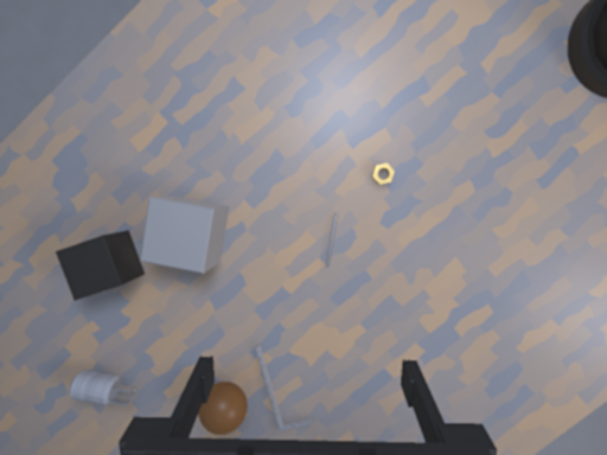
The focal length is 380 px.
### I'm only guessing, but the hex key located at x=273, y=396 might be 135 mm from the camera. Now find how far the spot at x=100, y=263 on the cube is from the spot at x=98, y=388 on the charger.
roughly 117 mm

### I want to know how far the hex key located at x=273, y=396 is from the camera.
Estimated at 352 mm.

